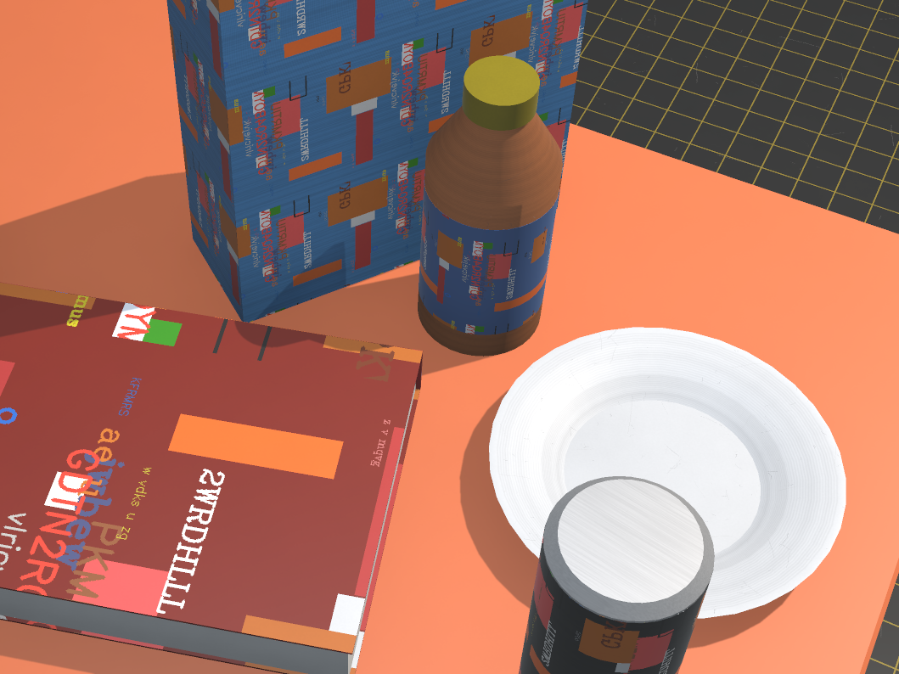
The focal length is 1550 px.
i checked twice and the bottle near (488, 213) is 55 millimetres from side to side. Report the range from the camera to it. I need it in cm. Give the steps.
Actual span ≈ 5.5 cm, as given
Edges: (422, 201), (555, 210)
Span in pixels = √((555 − 422)² + (210 − 201)²) = 133 px
Distance = focal length × actual span / span in pixels = 1550 × 5.5 / 133 = 64.1 cm
